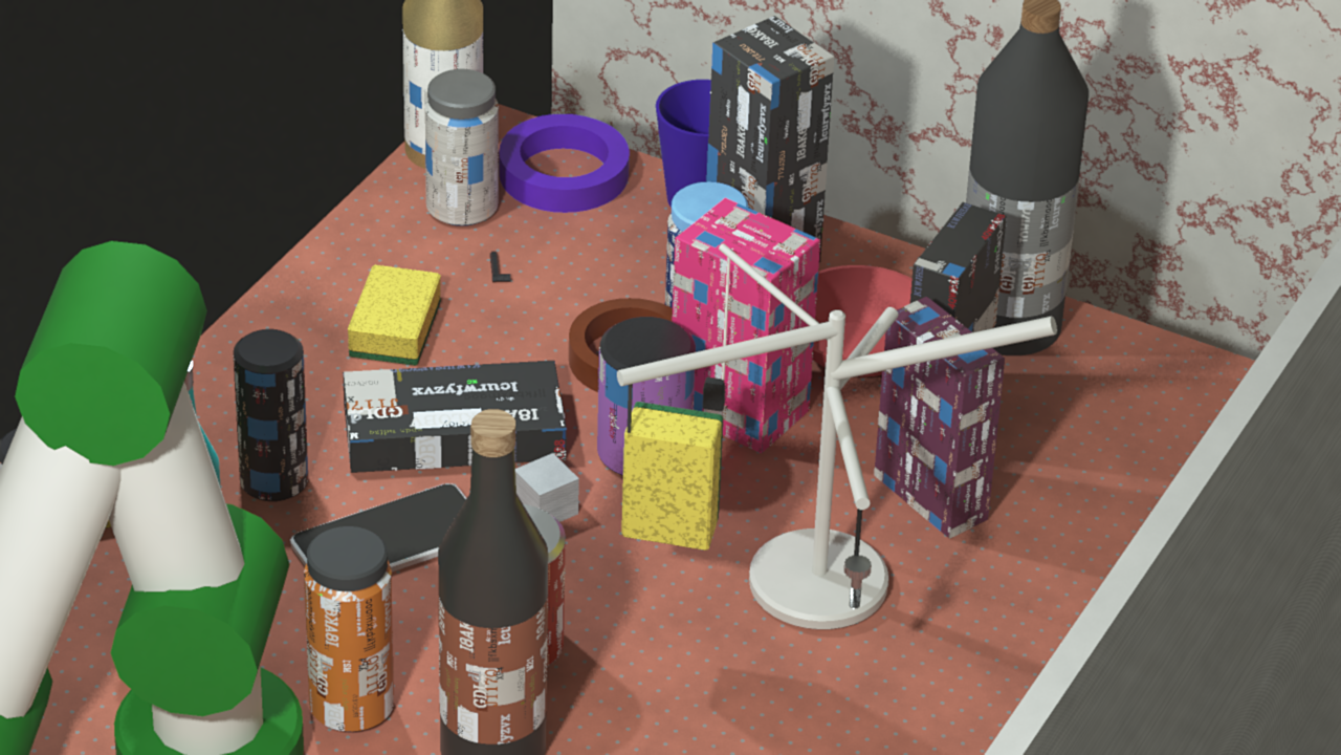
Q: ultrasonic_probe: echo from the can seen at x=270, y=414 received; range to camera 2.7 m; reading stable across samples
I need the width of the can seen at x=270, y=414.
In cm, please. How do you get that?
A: Distance ≈ 270.0 cm (as stated)
Edges: (237, 417), (305, 413)
Size in pixels = √((305 − 237)² + (417 − 413)²) = 68 px
Focal length ≈ 3890 px
Actual size = distance × size in pixels / focal length = 270.0 × 68 / 3890 = 4.7 cm
